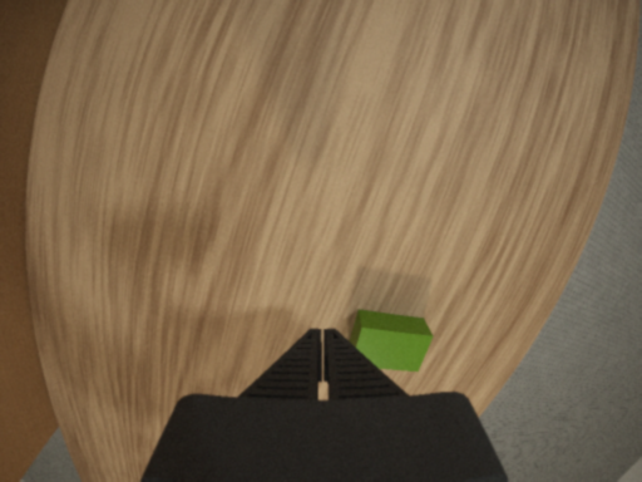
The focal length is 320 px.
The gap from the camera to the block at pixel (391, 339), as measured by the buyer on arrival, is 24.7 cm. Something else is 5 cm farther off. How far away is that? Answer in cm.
29.7 cm
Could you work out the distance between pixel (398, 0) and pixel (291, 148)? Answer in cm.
14.7 cm
